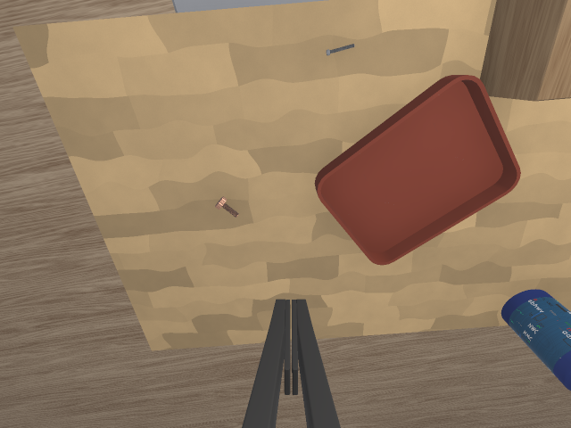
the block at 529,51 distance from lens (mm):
205
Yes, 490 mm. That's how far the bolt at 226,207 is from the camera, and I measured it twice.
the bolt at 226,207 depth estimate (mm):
490
